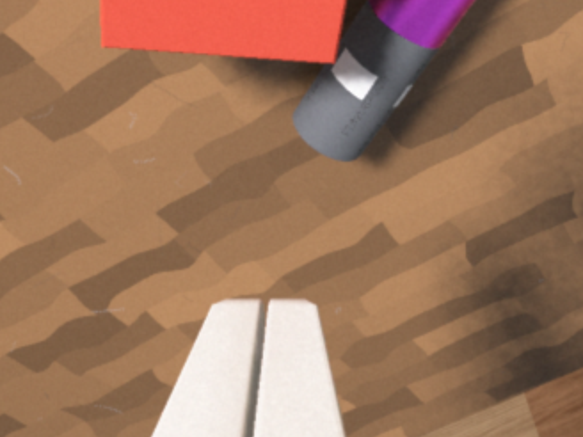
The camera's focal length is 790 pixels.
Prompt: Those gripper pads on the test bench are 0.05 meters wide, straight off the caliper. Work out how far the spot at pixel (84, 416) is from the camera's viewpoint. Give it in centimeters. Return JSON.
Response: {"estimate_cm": 26.7}

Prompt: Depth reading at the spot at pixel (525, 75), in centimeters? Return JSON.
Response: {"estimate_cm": 18.4}

